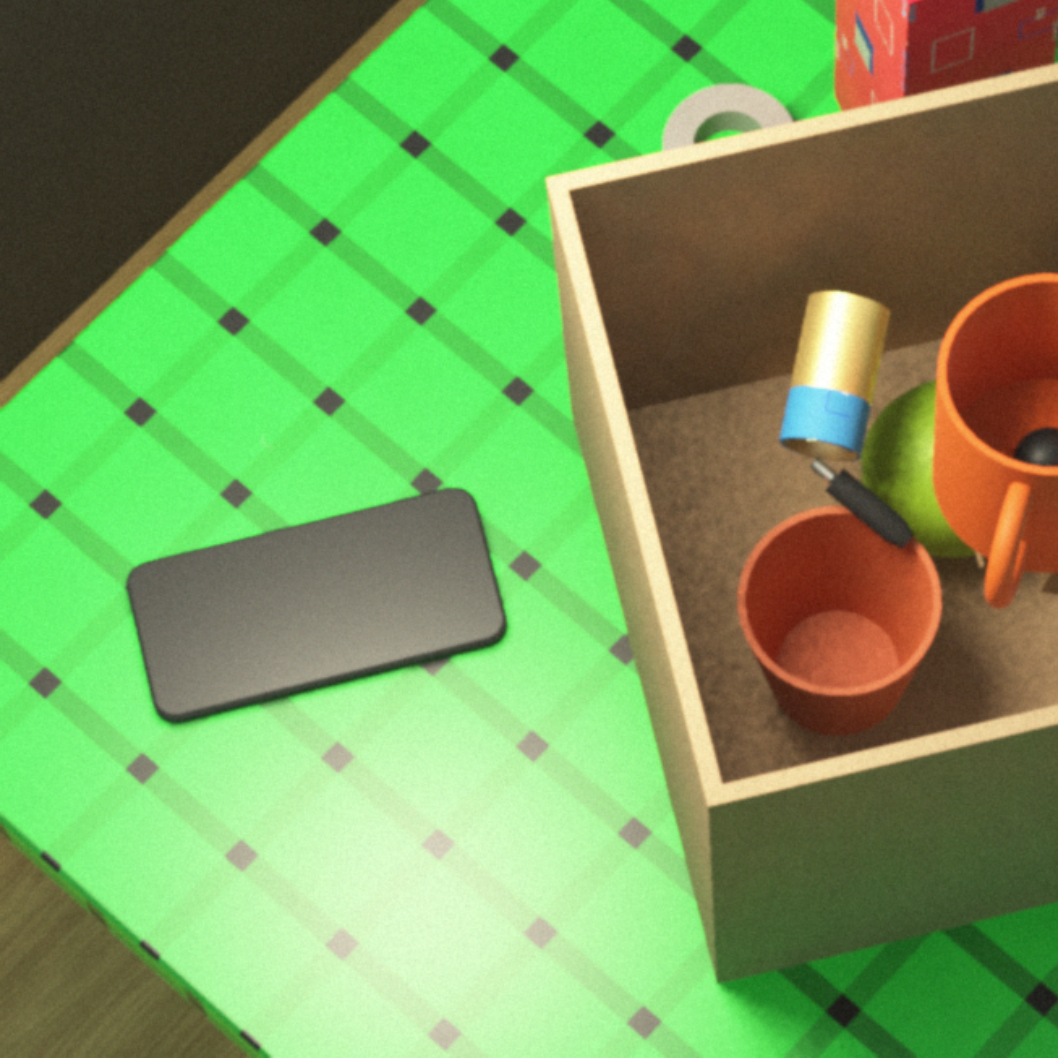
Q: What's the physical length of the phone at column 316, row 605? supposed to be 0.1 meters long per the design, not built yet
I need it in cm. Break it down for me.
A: Distance ≈ 191.3 cm
Endpoints: (140, 647), (491, 562)
Size in the image = √((491 - 140)² + (647 - 562)²) = 361 px
Focal length ≈ 4610 px
True size = distance × size in the image / focal length = 191.3 × 361 / 4610 = 15.0 cm
